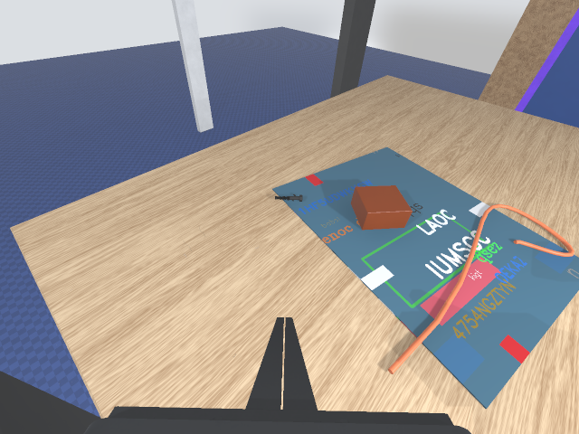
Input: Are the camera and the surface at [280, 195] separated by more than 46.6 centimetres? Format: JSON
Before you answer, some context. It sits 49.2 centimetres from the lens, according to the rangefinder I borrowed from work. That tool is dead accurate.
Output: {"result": true}
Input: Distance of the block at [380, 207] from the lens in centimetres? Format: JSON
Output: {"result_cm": 42.2}
